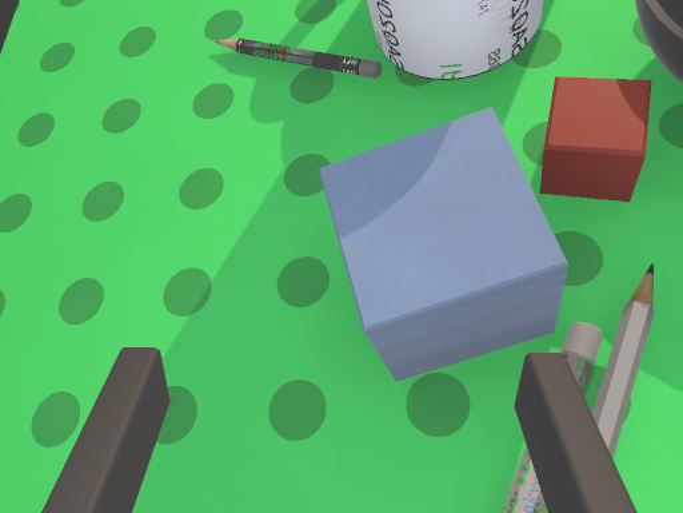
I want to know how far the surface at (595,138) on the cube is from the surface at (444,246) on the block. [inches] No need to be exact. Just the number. 3
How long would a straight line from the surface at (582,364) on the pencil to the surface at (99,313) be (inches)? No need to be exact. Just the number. 7
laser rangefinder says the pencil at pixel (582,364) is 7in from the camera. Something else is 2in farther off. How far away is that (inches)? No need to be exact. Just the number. 9
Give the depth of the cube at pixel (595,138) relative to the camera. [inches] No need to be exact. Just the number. 7
